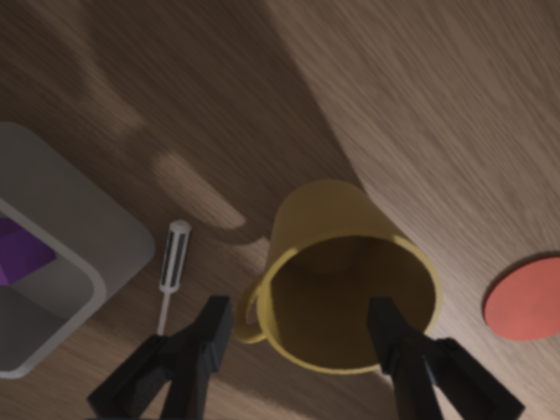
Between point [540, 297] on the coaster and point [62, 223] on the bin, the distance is 37 centimetres.
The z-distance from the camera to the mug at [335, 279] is 19 centimetres.
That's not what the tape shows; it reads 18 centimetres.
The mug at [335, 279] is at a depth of 18 centimetres.
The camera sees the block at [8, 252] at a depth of 17 centimetres.
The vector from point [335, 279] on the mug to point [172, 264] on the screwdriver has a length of 13 centimetres.
